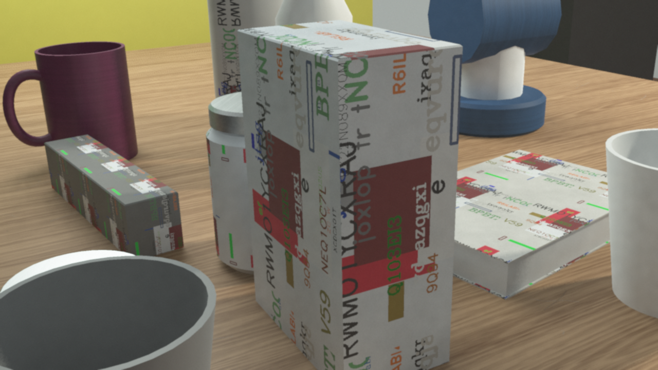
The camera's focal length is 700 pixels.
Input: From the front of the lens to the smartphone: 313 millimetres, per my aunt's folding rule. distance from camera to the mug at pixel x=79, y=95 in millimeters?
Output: 640 millimetres
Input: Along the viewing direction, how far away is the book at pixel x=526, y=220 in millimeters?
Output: 464 millimetres
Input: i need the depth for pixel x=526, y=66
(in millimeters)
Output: 1081 millimetres
